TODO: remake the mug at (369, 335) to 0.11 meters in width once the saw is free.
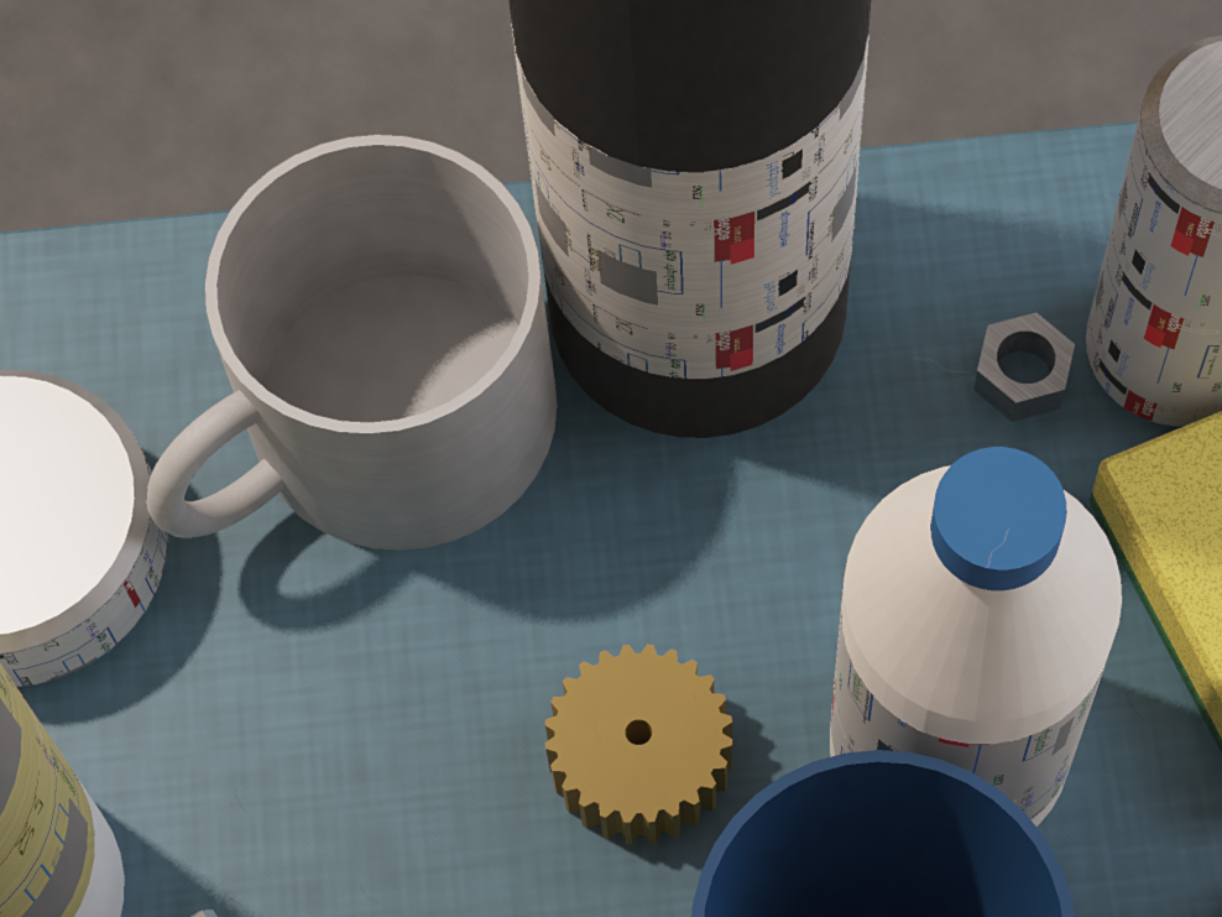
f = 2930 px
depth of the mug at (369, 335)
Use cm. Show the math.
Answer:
Real size ≈ 9.1 cm
Edge pixels: (211, 331), (550, 352)
Size in pixels = √((550 − 211)² + (352 − 331)²) = 340 px
Depth = focal length × real size ÷ size in pixels = 2930 × 9.1 ÷ 340 = 78.4 cm
